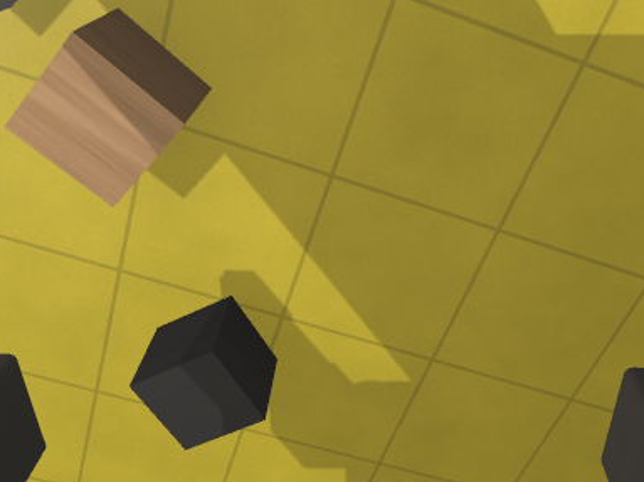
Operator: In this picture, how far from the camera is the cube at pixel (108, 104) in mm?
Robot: 151 millimeters
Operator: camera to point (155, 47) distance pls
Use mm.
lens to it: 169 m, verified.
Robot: It looks closer to 169 millimeters, so I'd double-check that 169 m.
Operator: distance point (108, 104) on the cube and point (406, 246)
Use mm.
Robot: 91 millimeters
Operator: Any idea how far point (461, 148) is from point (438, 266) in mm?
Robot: 38 millimeters
